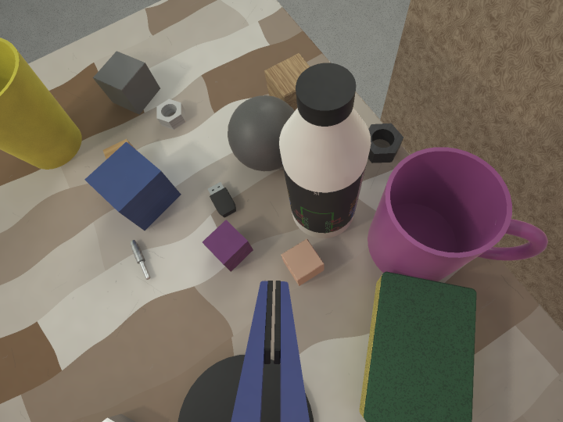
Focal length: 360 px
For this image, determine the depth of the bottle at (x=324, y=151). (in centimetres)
20.1 cm

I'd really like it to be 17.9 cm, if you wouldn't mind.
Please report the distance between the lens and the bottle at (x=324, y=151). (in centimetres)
20.1 cm

